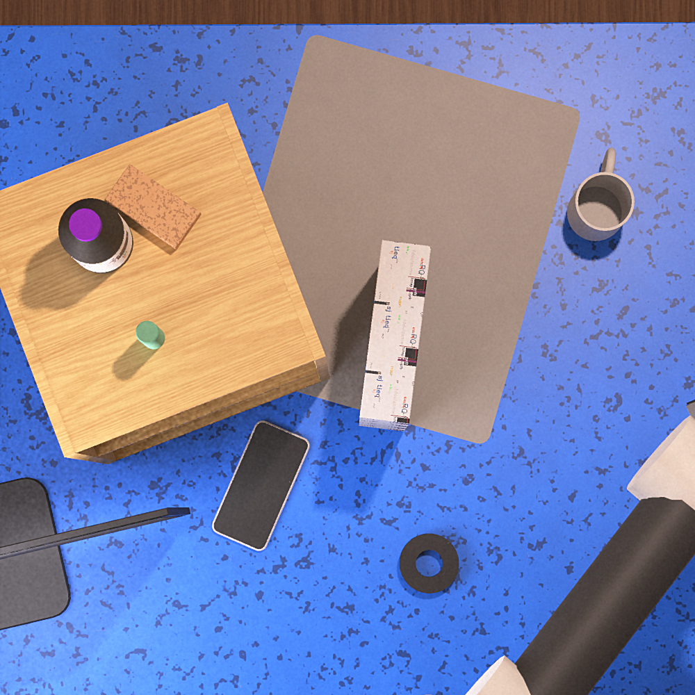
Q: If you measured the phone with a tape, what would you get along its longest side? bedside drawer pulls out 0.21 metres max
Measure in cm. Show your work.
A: Distance ≈ 292.9 cm
Endpoints: (236, 541), (285, 429)
Span in pixels = √((285 − 236)² + (541 − 429)²) = 122 px
Focal length ≈ 2470 px
Real span = distance × span in pixels / focal length = 292.9 × 122 / 2470 = 14.5 cm
